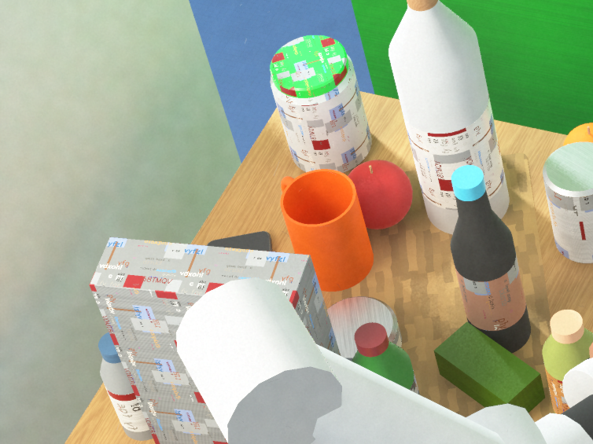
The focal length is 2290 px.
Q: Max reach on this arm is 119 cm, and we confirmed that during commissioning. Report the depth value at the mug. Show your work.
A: Actual size ≈ 12.5 cm
Edges: (311, 172), (343, 289)
Size in pixels = sqrt((343 - 311)^2 + (289 - 172)^2) = 121 px
Depth = focal length * actual size / size in pixels = 2290 * 12.5 / 121 = 236.6 cm
